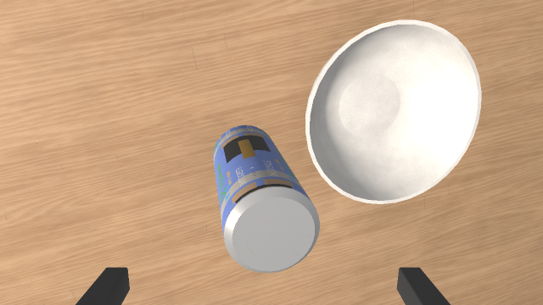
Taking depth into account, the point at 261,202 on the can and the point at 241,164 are 47mm apart.
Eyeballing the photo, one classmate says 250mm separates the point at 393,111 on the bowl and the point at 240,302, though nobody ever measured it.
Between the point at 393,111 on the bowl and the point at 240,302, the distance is 234mm.
